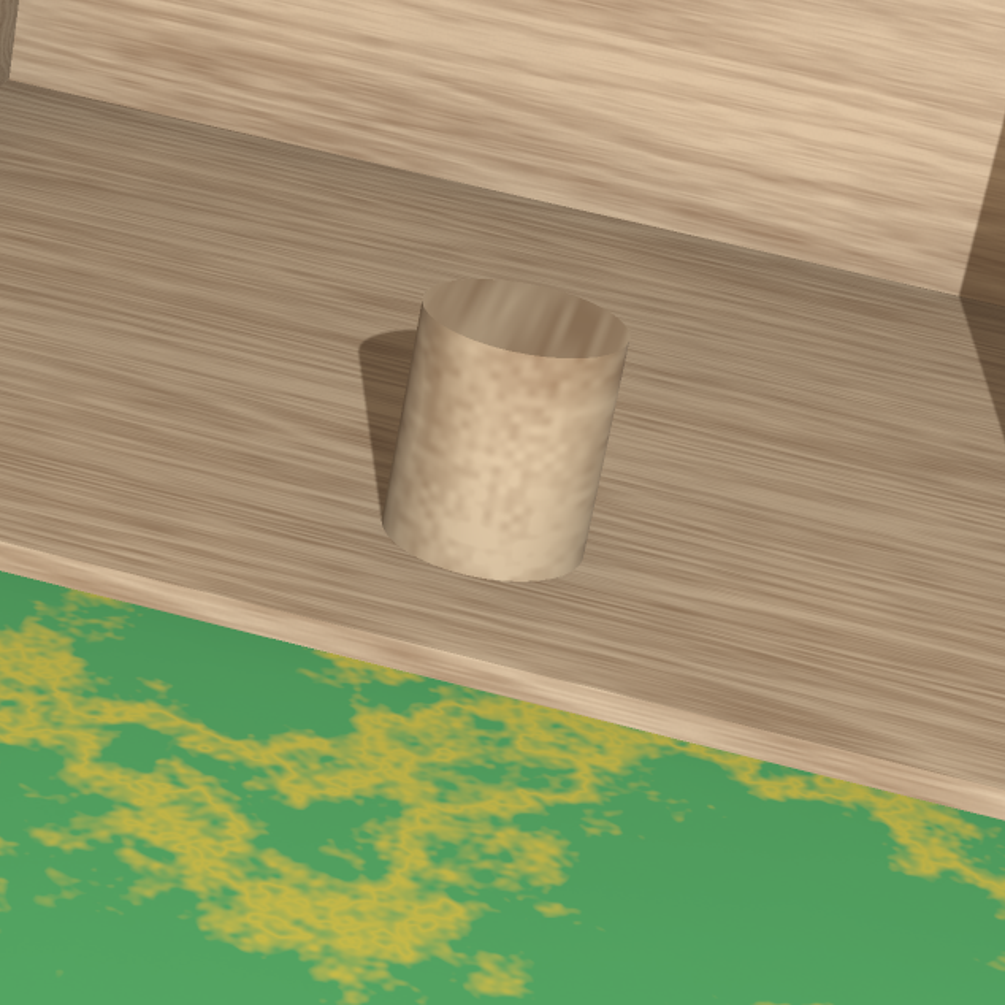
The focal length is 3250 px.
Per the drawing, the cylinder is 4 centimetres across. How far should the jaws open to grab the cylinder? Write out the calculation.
Real size ≈ 4.0 cm (from the question)
So the width is 4.0 cm.
